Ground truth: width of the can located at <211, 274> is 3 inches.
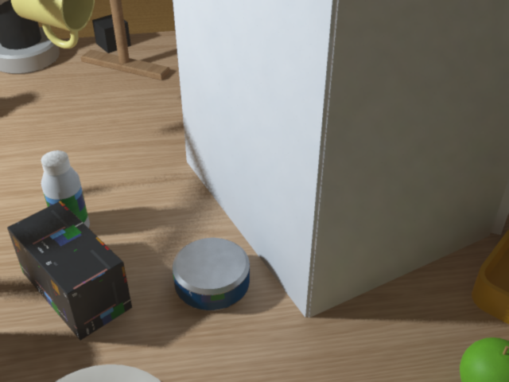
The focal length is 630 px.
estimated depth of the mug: 29 inches.
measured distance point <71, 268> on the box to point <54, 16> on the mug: 13 inches.
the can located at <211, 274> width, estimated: 3 inches.
